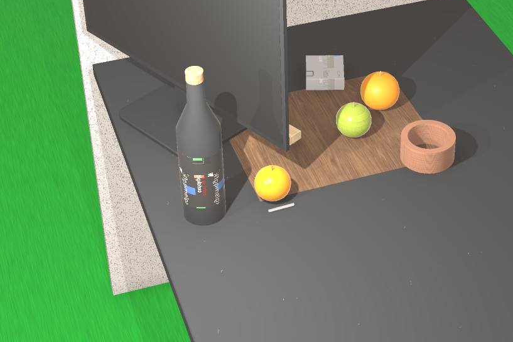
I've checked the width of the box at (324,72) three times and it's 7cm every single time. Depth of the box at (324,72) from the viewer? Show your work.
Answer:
True span ≈ 7.0 cm (given)
Endpoints: (306, 72), (343, 72)
Span in the image = 343 − 306 = 37 px
Focal length ≈ 1270 px
Distance from the camera = focal length × true span / span in the image = 1270 × 7.0 / 37 = 240.3 cm
